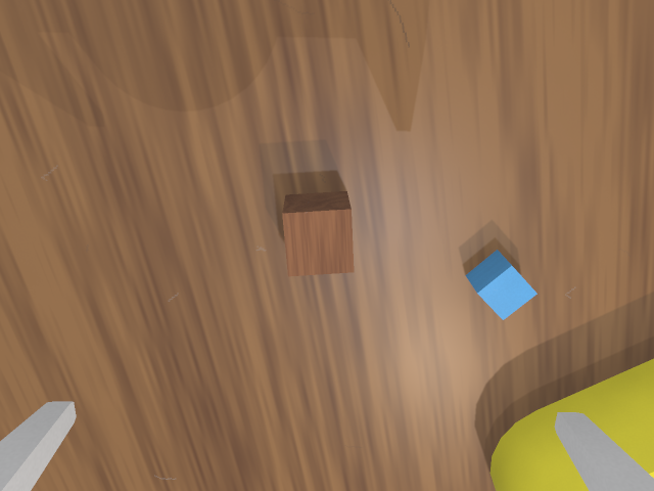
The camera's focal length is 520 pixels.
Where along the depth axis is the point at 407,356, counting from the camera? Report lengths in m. 0.264 m
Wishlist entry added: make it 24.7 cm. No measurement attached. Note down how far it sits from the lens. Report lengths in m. 0.264 m
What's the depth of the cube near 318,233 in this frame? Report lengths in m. 0.21 m
